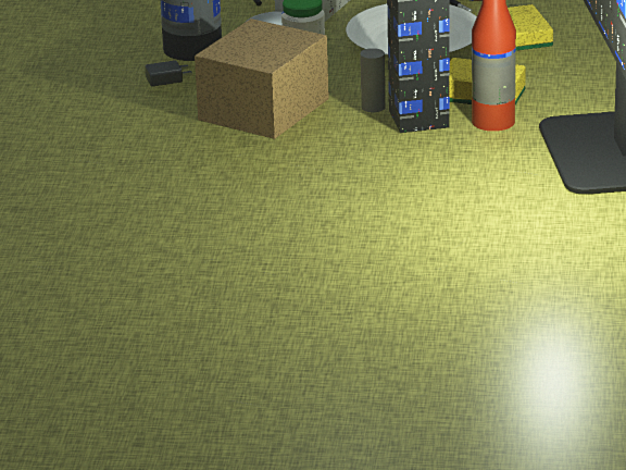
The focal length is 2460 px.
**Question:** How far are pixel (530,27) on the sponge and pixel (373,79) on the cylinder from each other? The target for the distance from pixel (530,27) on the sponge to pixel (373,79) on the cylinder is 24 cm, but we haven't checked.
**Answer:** 32 cm

